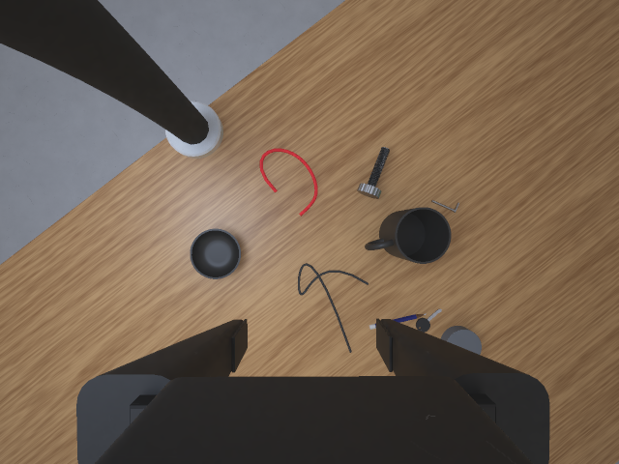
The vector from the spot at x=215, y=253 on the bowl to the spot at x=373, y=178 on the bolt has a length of 29.1cm.
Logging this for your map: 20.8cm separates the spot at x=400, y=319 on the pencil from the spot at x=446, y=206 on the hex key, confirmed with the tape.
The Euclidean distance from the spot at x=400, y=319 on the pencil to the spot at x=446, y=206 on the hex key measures 20.8cm.
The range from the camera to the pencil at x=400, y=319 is 54.8cm.
